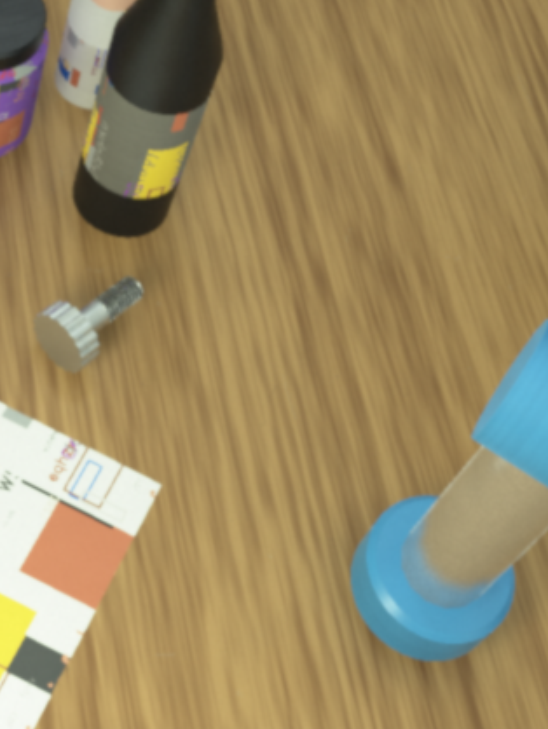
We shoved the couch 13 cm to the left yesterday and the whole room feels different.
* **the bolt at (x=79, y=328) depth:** 78 cm
